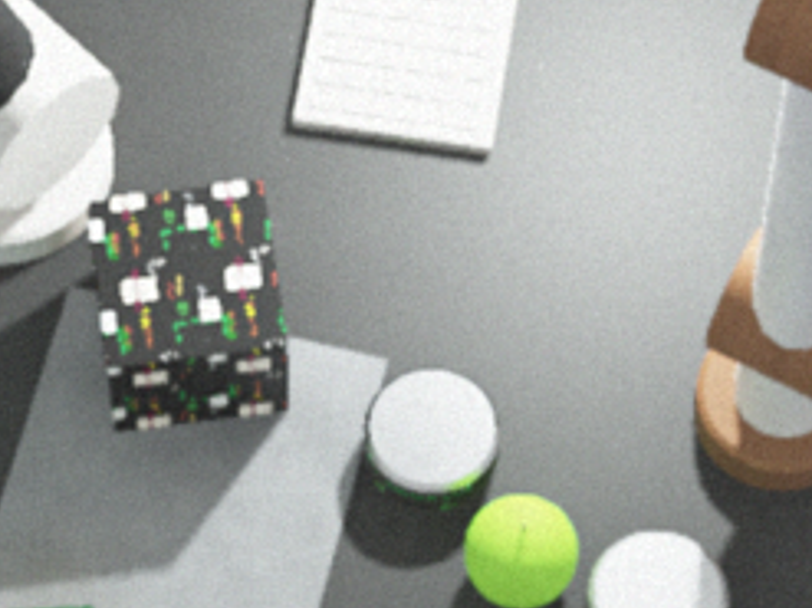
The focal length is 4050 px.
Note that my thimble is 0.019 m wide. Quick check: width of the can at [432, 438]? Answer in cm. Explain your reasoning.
Depth ≈ 251.0 cm
Opposite edges: (363, 438), (498, 438)
Size in pixels = 498 − 363 = 135 px
Real size = depth × size in pixels ÷ focal length = 251.0 × 135 ÷ 4050 = 8.4 cm
